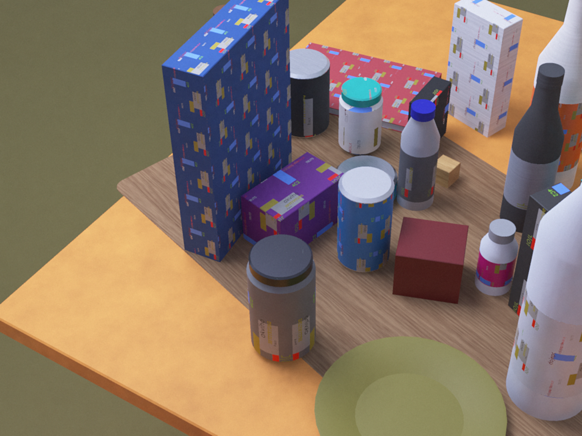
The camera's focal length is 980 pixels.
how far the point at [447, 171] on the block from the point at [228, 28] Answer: 14.8 in
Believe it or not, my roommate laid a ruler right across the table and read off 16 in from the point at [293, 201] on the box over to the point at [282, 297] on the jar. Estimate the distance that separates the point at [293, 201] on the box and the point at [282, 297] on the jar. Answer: 16 in
